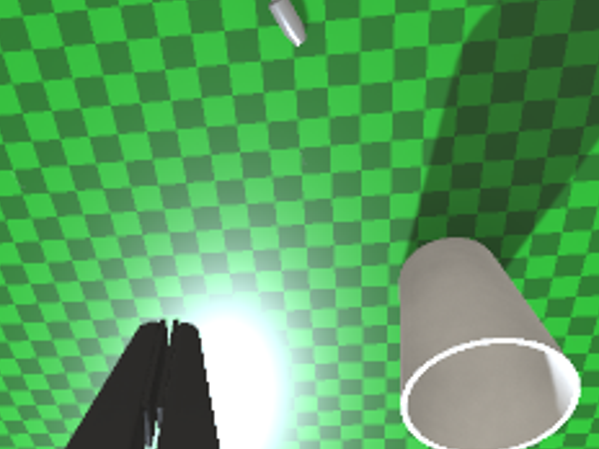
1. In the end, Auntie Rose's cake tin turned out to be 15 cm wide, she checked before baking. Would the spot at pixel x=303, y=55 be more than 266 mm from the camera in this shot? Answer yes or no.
yes
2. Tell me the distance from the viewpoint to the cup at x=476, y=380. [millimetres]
373 mm
